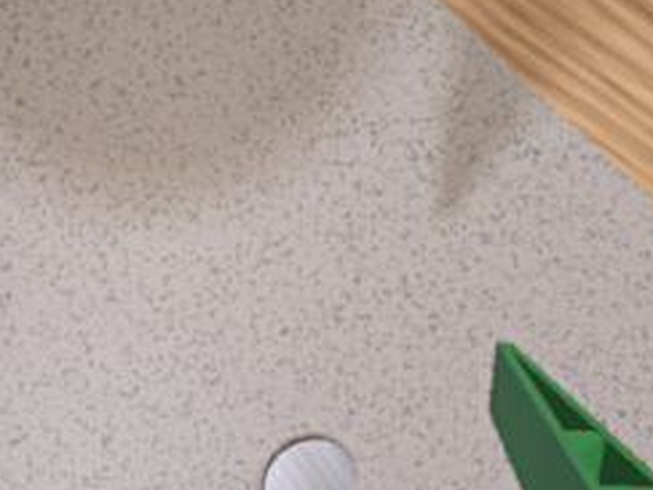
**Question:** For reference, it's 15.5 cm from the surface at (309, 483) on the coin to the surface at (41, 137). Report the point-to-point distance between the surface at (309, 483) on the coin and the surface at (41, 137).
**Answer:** 15.5 cm

